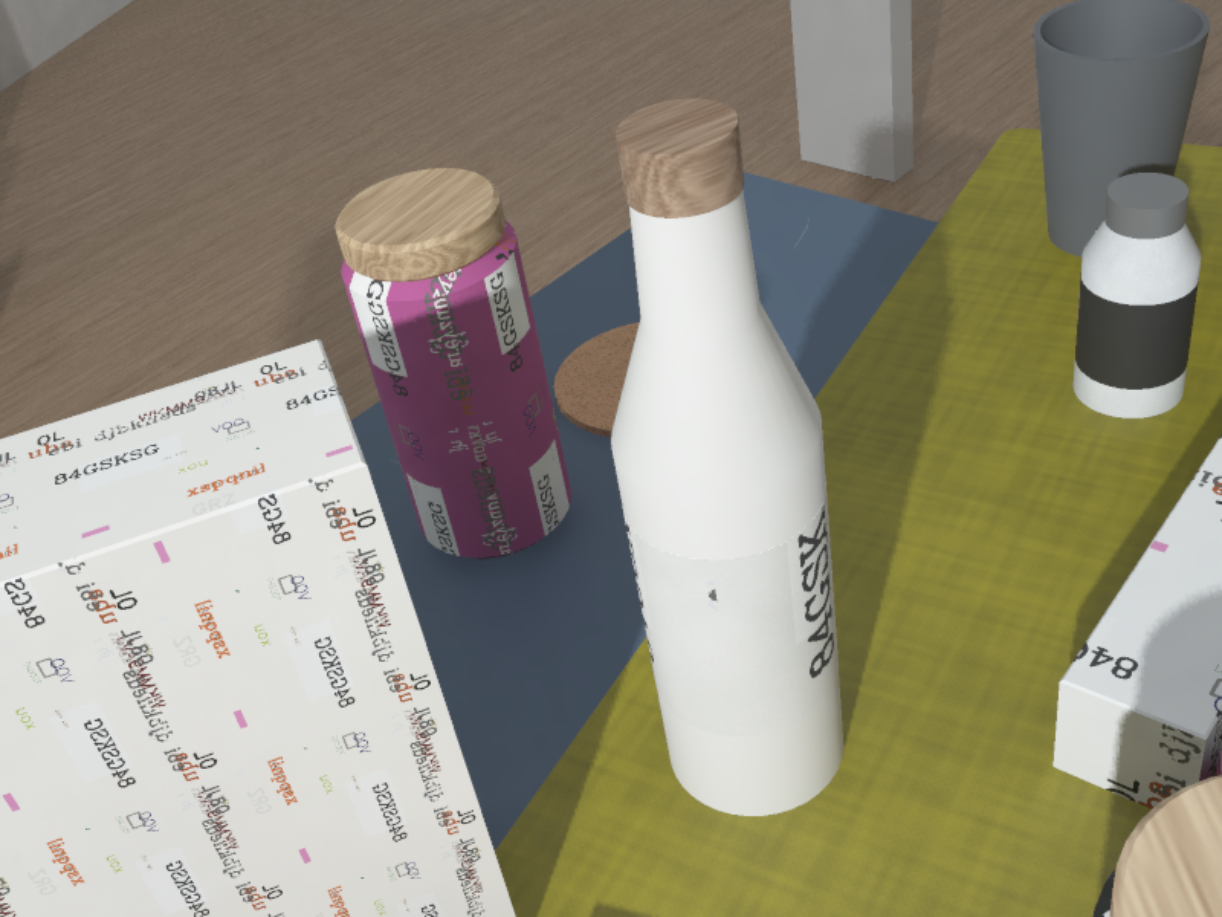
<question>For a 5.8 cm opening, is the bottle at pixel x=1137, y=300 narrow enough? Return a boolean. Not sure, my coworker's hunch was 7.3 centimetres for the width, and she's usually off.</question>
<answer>True</answer>
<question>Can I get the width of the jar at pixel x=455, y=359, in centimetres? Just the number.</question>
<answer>6.4</answer>
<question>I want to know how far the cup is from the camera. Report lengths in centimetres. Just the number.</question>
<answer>62.1</answer>
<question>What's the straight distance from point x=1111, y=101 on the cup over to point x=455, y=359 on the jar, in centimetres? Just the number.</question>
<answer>32.8</answer>
